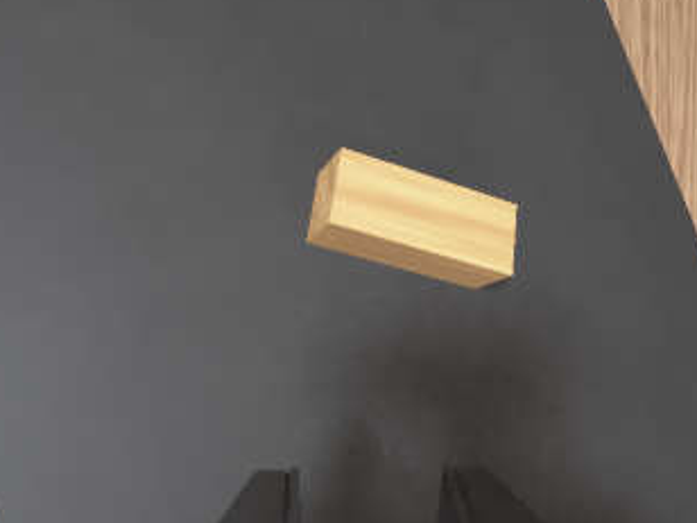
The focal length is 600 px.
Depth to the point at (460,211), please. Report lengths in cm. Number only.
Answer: 17.8
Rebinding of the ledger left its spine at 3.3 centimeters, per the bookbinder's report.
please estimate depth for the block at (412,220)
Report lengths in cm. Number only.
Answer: 17.1
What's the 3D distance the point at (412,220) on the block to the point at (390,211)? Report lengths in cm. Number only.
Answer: 0.7
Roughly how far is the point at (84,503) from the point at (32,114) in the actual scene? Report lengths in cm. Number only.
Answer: 10.1
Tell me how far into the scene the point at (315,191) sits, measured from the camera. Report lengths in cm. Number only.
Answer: 18.3
